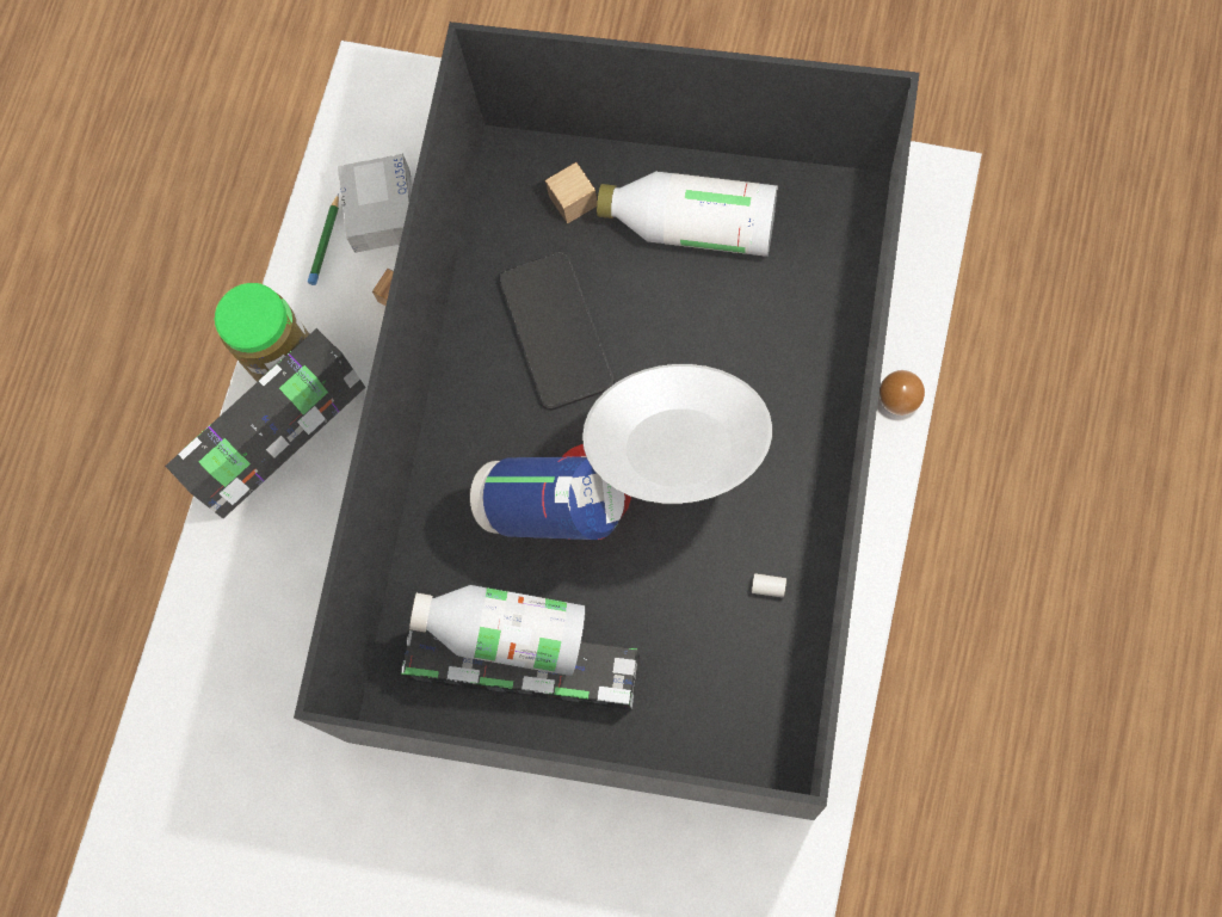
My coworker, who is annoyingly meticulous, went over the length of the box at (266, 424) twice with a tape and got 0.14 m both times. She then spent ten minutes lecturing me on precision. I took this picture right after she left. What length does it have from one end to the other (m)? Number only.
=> 0.14
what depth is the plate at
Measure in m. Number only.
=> 1
